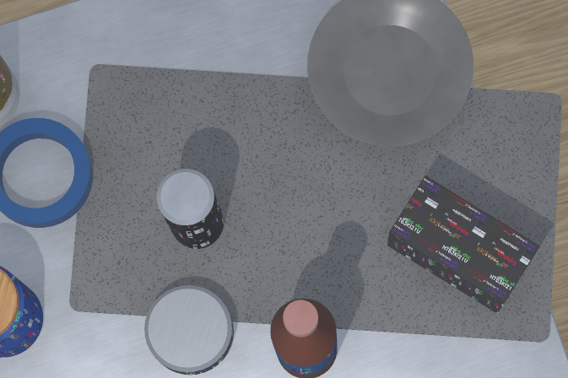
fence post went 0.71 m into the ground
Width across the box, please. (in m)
0.08
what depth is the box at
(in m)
1.65
